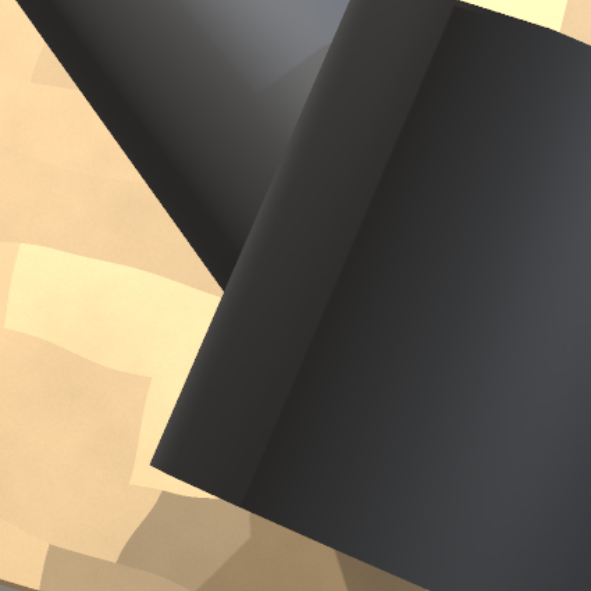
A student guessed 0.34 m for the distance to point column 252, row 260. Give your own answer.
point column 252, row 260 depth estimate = 0.272 m
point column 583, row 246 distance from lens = 0.254 m
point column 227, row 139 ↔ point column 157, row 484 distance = 0.565 m
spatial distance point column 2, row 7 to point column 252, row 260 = 0.601 m
